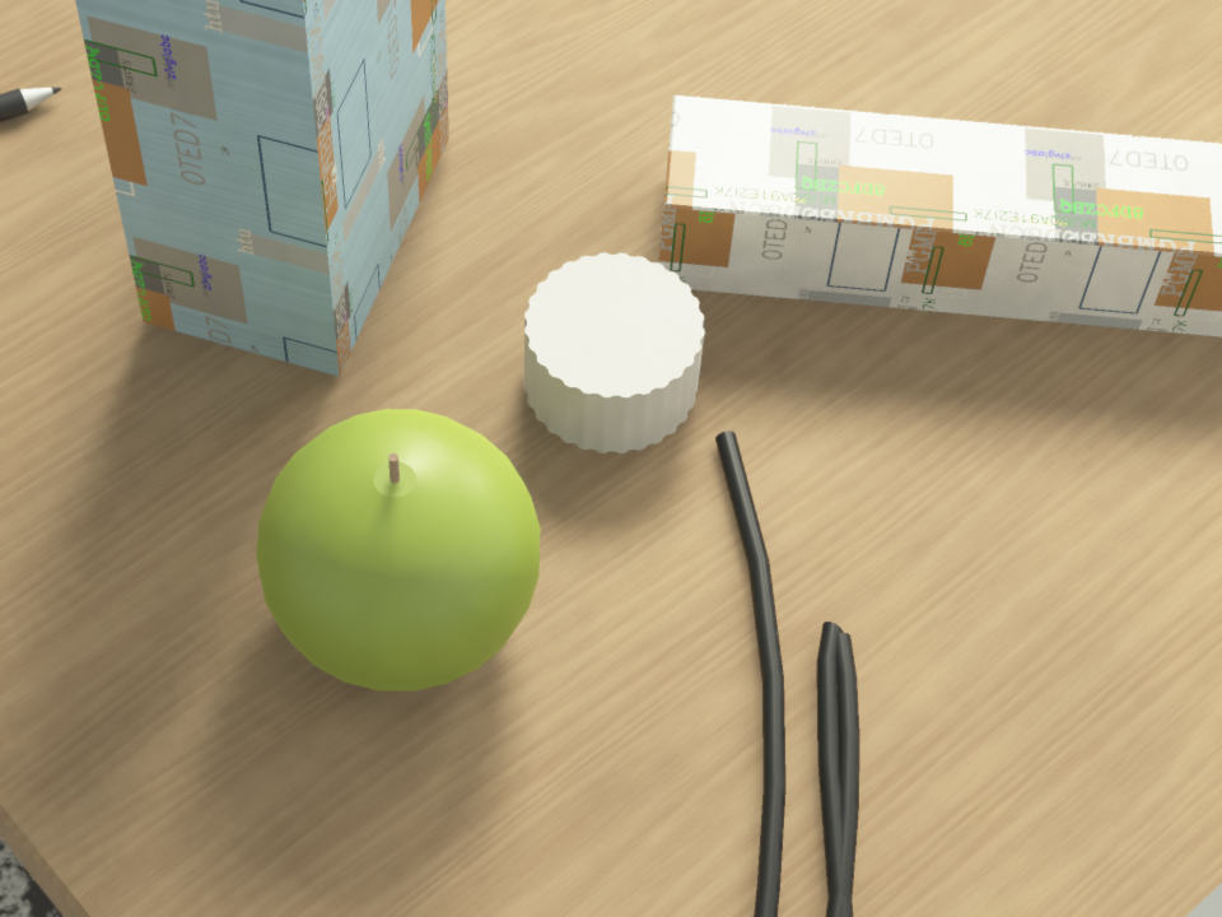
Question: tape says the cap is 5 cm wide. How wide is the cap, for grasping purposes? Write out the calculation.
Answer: True span = 5.0 cm (from the question)
There's nothing to calculate: the width is 5.0 cm.
